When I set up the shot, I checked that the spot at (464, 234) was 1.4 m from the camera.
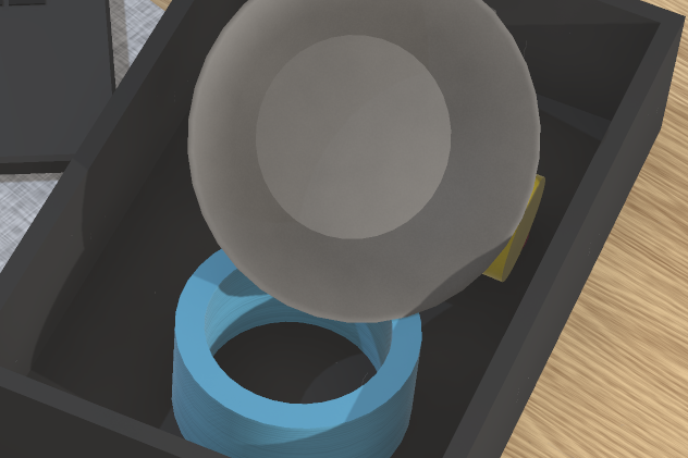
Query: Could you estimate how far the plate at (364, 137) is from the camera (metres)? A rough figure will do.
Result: 1.4
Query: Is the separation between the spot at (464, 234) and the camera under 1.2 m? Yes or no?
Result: No
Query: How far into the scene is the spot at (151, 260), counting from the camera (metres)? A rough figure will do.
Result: 1.5
